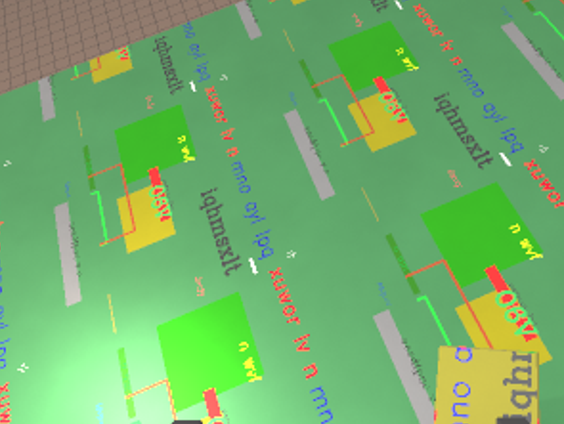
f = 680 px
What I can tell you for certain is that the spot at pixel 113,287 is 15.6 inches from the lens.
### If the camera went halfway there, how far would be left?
7.8 inches

